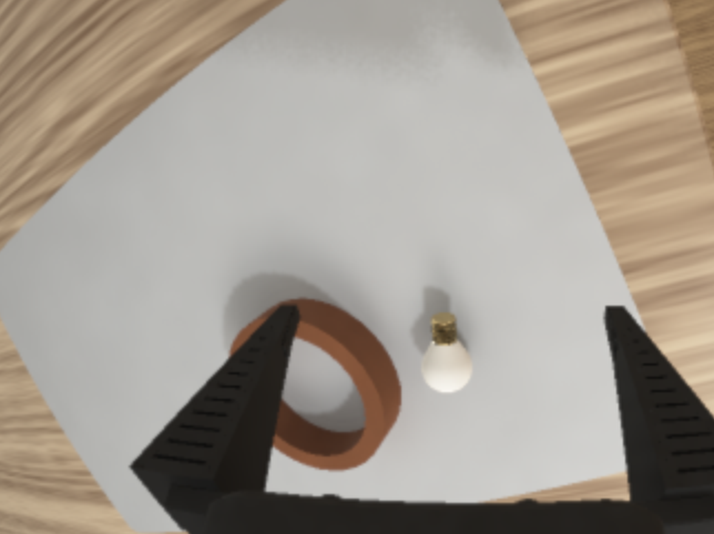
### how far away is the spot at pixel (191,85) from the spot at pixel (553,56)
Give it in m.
0.191 m

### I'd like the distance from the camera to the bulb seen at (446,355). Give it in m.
0.269 m

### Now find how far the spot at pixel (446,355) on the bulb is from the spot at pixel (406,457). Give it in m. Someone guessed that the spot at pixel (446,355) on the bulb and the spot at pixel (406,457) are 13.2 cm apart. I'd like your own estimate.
0.093 m

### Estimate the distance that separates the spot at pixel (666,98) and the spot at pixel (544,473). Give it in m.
0.202 m

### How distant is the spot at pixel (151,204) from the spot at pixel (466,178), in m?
0.199 m

